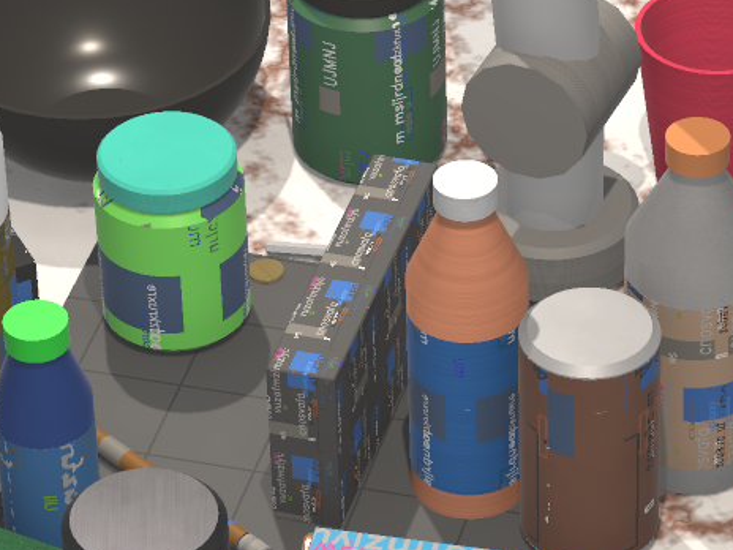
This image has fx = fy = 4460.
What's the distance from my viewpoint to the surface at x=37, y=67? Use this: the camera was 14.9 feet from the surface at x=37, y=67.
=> 14.9 feet
